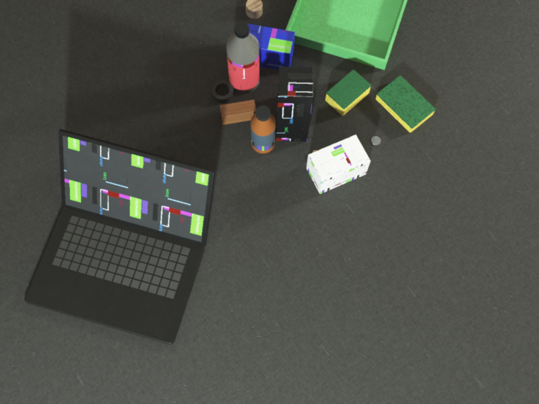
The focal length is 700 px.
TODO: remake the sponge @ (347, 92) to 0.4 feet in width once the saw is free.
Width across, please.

approx. 0.2 feet

